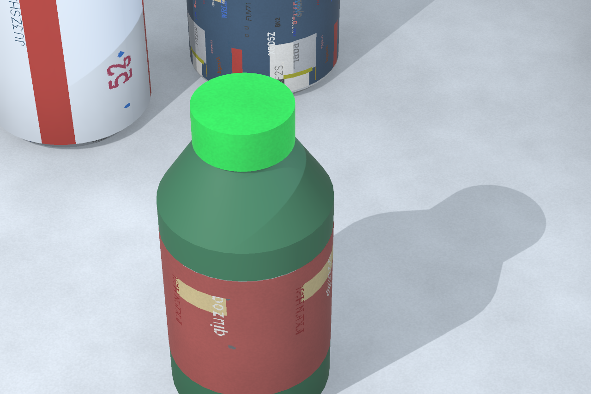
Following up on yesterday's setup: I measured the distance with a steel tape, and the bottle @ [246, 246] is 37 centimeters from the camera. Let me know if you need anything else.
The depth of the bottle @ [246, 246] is 37 centimeters.
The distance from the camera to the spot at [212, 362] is 40 centimeters.
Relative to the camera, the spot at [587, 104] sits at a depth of 56 centimeters.
